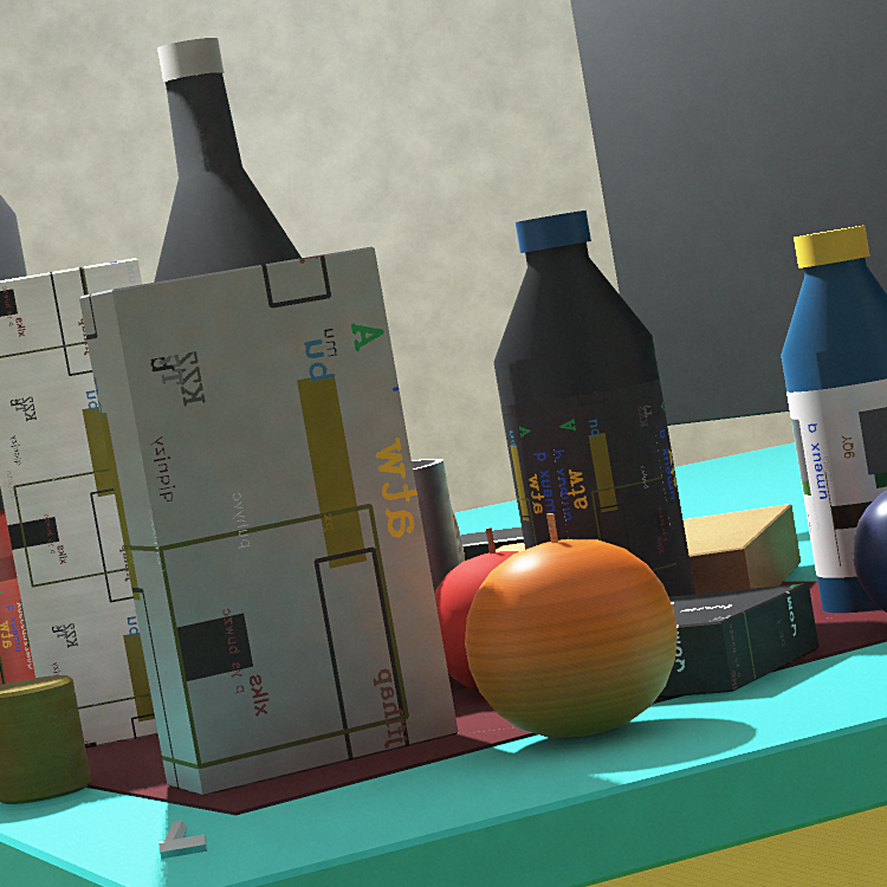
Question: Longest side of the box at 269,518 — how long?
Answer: 18 centimetres

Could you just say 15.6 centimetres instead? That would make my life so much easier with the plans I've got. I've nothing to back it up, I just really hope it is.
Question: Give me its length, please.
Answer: 18 centimetres

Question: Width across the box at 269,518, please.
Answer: 10.7 centimetres

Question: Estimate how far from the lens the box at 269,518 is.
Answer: 102.5 centimetres

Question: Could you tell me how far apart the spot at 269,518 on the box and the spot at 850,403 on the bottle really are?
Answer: 28.2 centimetres

